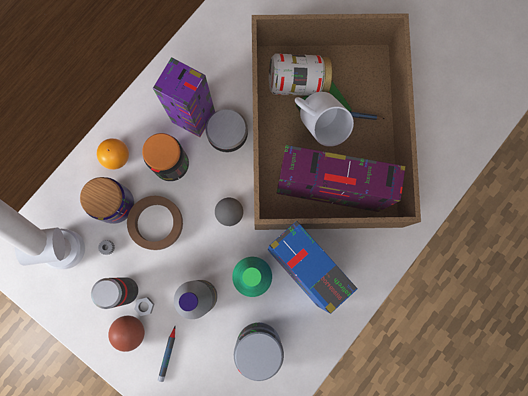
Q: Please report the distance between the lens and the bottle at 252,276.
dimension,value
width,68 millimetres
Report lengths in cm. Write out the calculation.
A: Physical span = 6.8 cm (given)
Opposite edges: (238, 262), (266, 290)
Span in the image = √((266 − 238)² + (290 − 262)²) = 40 px
Focal length ≈ 510 px
Depth = focal length × physical span ÷ span in the image = 510 × 6.8 ÷ 40 = 86.7 cm
